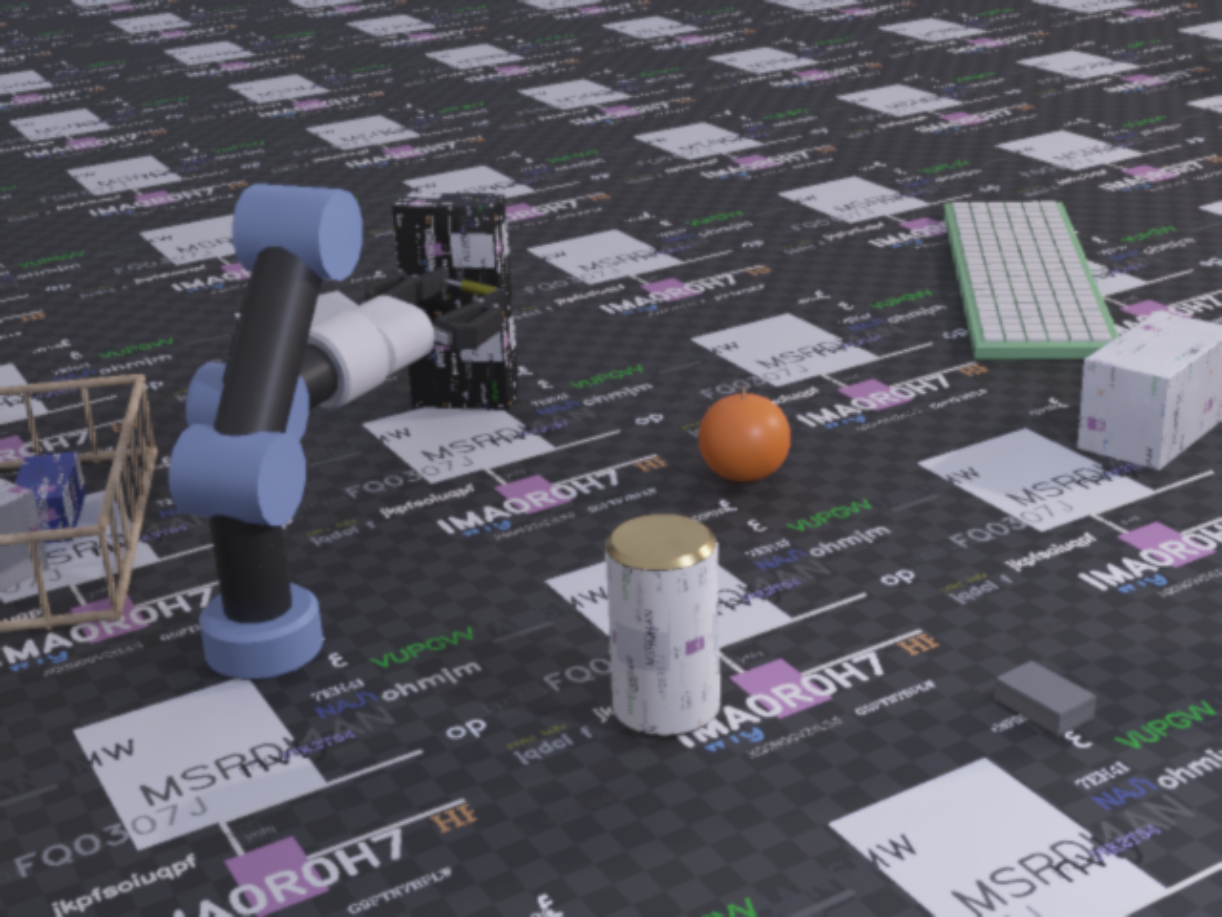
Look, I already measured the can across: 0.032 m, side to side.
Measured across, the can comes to 0.032 m.
